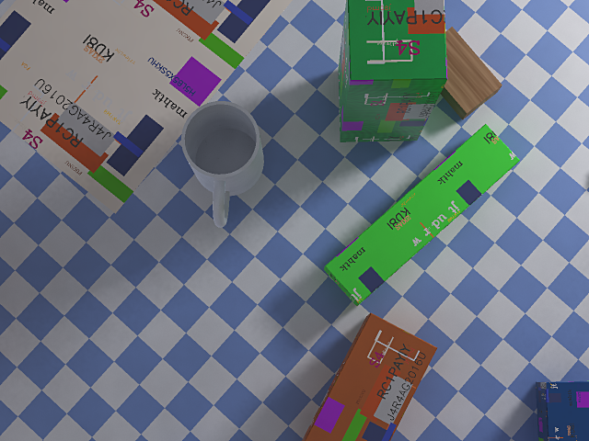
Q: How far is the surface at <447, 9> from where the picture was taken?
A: 1018 millimeters.
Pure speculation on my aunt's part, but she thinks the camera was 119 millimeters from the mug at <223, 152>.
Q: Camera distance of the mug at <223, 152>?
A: 996 millimeters.
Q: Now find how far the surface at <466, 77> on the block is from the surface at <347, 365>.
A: 292 millimeters.
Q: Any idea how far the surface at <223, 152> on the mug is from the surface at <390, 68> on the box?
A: 255 millimeters.
